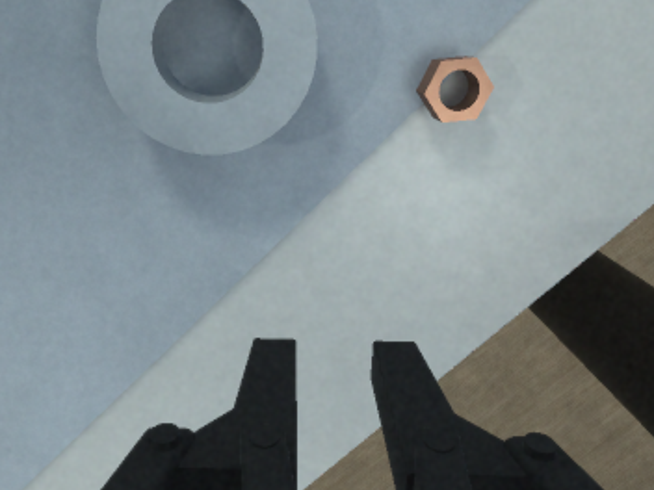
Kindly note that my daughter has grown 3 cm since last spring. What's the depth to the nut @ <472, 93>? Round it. 18 cm
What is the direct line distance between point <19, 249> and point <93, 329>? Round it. 4 cm
